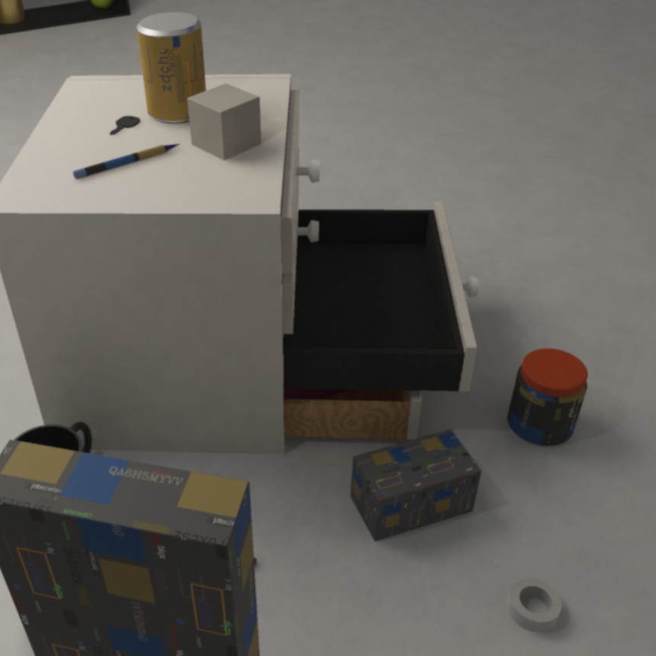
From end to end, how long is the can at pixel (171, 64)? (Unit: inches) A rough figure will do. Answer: 5 inches
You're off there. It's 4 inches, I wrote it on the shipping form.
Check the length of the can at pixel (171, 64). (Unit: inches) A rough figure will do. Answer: 4 inches
